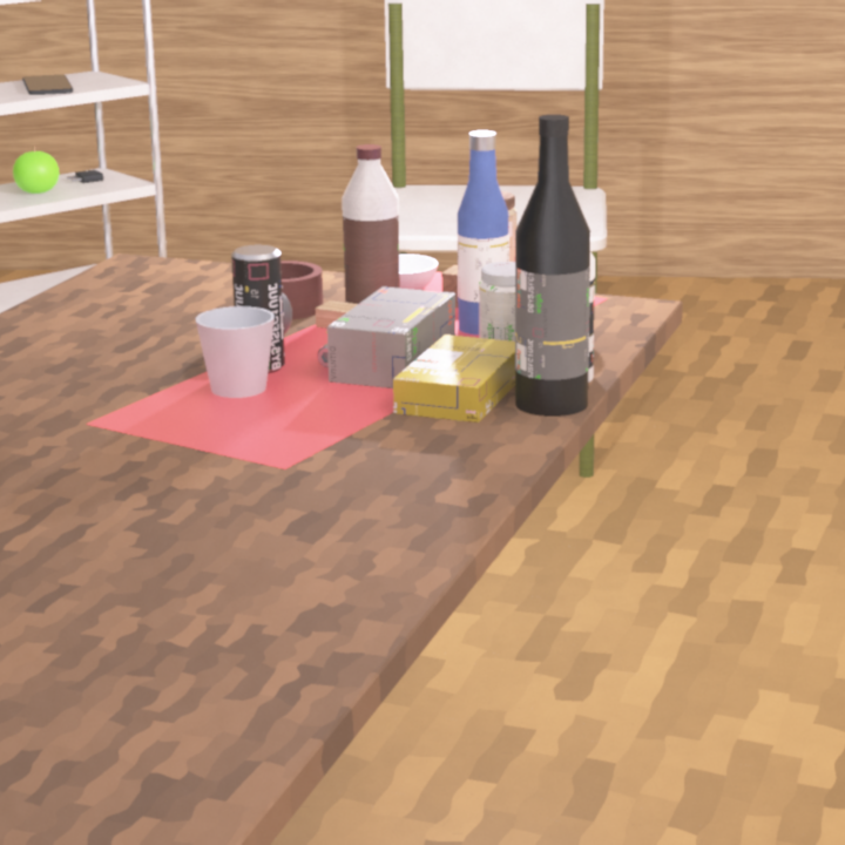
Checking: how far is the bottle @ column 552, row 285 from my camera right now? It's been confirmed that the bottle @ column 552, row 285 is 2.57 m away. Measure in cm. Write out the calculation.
Depth ≈ 257.0 cm (from the question)
There's nothing to calculate: the depth is 257.0 cm.
